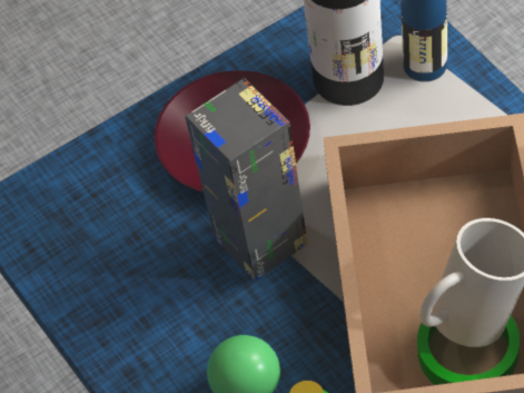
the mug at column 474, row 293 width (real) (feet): 0.2
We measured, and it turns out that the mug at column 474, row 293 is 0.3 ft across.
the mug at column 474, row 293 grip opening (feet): 0.3
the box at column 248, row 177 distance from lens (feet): 5.7
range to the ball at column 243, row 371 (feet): 5.7
